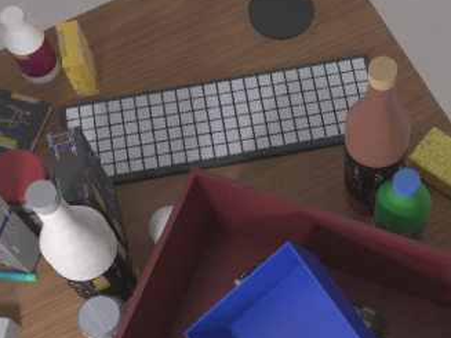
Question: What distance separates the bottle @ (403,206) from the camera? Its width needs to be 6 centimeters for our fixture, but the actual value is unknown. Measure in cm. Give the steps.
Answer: True size ≈ 6.2 cm
Edge pixels: (377, 196), (429, 209)
Apparent size = √((429 - 377)² + (209 - 196)²) = 54 px
Focal length ≈ 880 px
Distance from the camera = focal length × true size / apparent size = 880 × 6.2 / 54 = 101.0 cm
